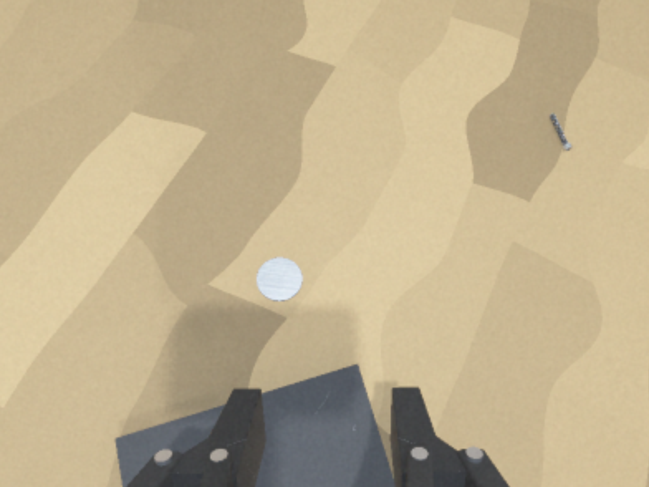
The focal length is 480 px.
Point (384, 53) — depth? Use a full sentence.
The scene depth at point (384, 53) is 26.3 cm.

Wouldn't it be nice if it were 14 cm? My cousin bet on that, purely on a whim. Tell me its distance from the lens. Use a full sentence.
The scene depth at point (384, 53) is 26.3 cm.

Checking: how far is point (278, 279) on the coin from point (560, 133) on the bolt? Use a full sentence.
From point (278, 279) on the coin to point (560, 133) on the bolt it is 16.7 cm.

